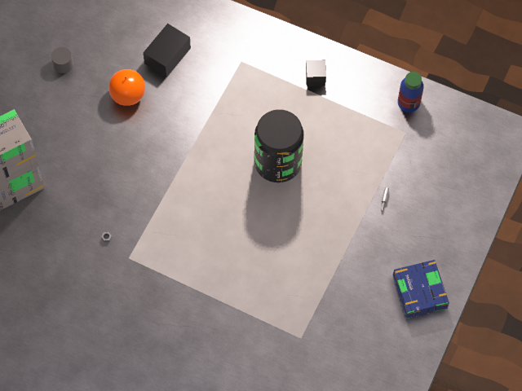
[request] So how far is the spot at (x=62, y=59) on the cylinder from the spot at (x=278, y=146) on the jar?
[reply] 47 cm
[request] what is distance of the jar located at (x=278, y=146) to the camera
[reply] 281 cm
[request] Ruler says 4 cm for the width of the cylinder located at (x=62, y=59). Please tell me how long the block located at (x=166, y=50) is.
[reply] 9 cm
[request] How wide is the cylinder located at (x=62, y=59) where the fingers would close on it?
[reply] 4 cm
